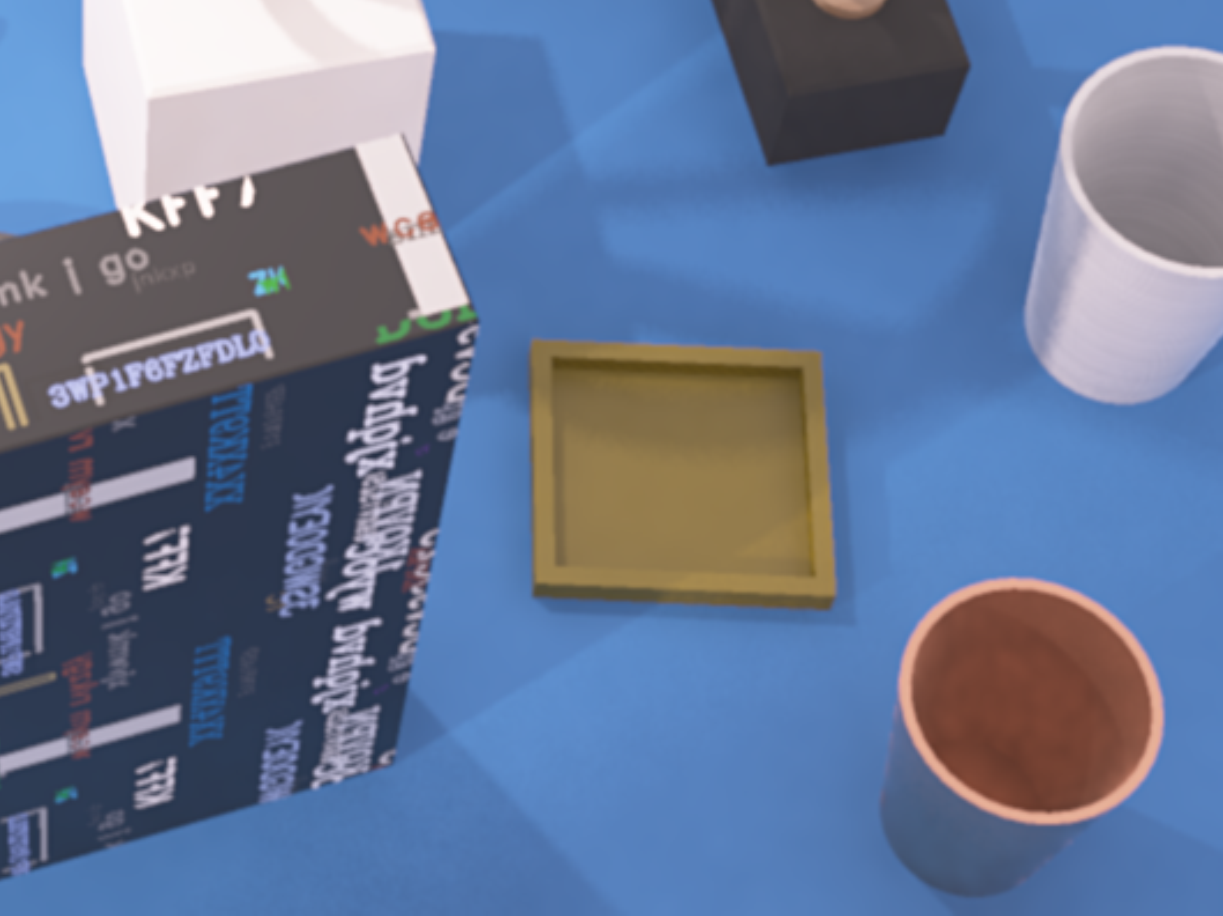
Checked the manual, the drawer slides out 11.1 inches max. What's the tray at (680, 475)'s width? Approximately 3.8 inches.
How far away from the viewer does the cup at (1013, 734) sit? Approximately 46.4 inches.
